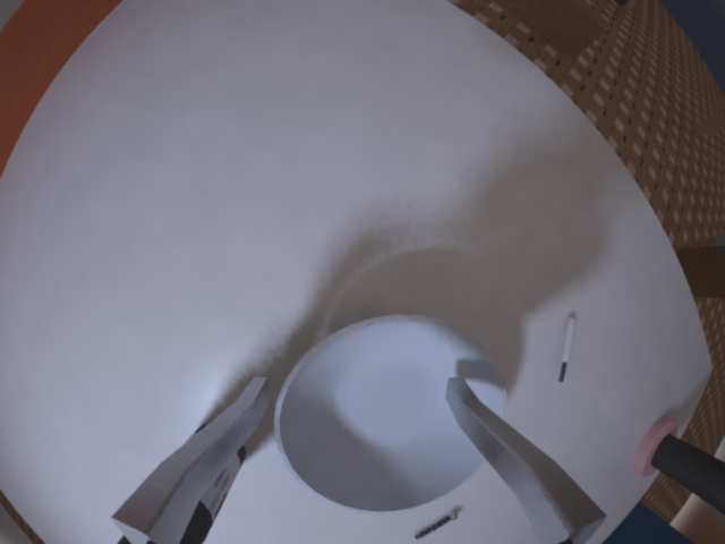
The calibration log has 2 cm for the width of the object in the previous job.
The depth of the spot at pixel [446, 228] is 18.8 cm.
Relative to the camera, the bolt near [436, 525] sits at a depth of 18.5 cm.
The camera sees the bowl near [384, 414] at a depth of 18.3 cm.
